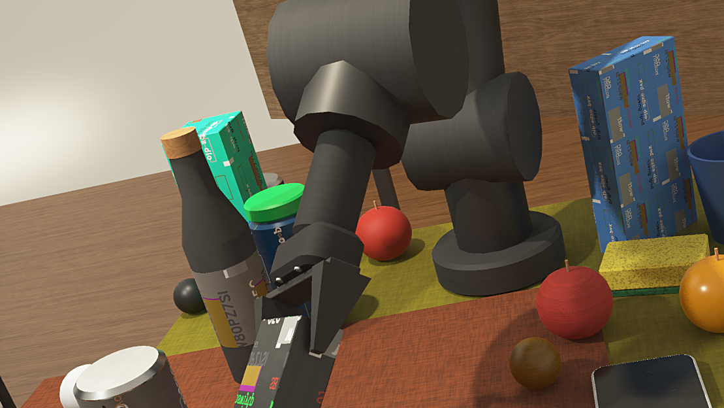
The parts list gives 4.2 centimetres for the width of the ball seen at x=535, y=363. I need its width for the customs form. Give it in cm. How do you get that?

Physical size ≈ 4.2 cm, as given
Answer: 4.2 cm
